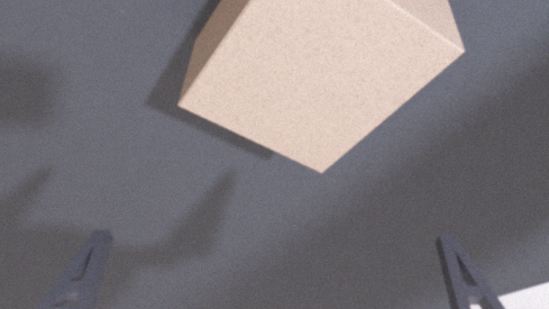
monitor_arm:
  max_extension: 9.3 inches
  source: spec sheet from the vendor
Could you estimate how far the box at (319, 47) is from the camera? About 6.7 inches.
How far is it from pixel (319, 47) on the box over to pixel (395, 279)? About 10.6 inches.
